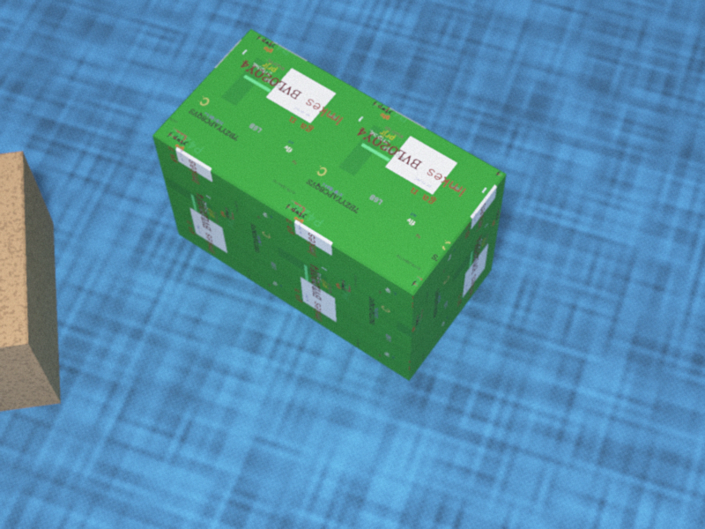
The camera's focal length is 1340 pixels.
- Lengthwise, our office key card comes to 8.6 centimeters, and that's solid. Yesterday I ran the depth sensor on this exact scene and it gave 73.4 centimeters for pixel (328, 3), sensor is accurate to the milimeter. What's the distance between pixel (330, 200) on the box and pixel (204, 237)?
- It comes to 10 centimeters.
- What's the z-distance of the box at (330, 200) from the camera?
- The depth is 56.9 centimeters.
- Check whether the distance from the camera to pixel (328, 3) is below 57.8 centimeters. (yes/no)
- no
